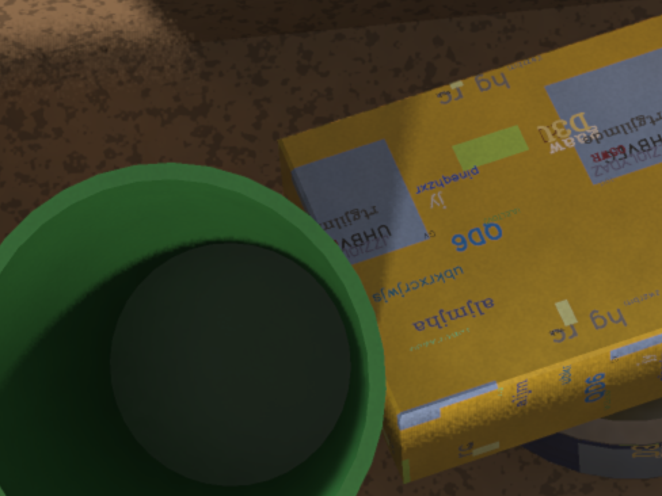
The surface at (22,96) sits 30 inches from the camera.
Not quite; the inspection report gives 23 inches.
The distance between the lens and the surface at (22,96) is 23 inches.
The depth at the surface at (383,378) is 17 inches.
